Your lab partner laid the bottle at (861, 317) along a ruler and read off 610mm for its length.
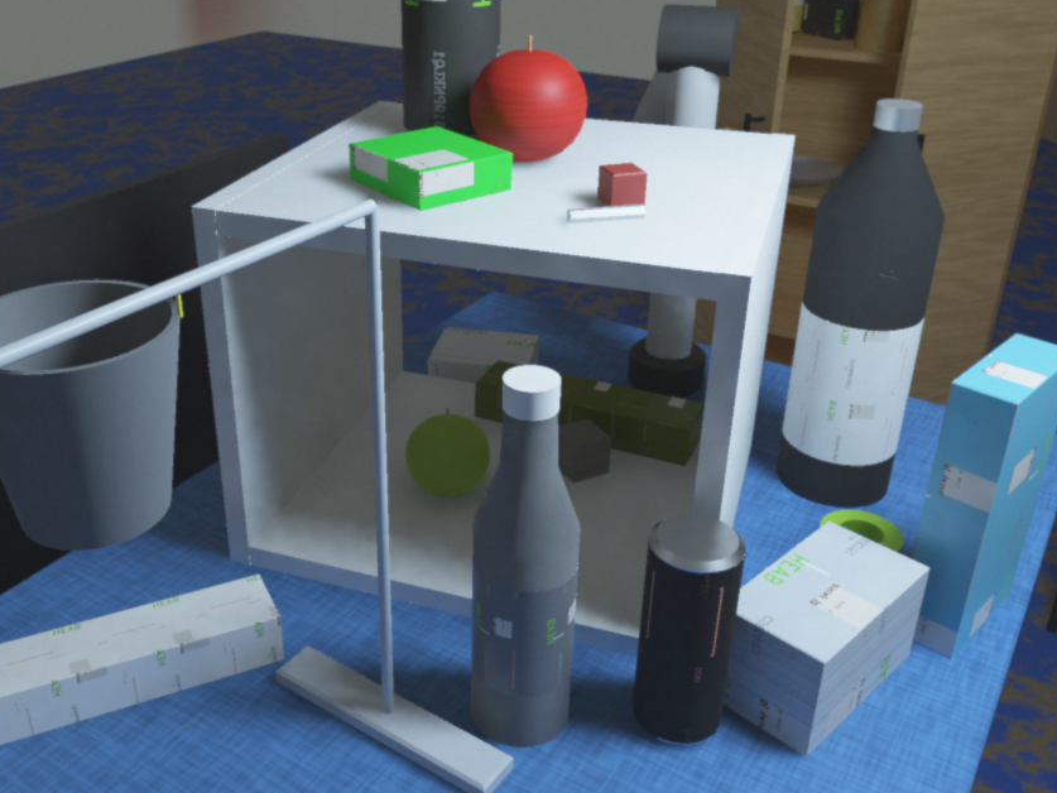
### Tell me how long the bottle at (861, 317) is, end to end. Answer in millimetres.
610 mm

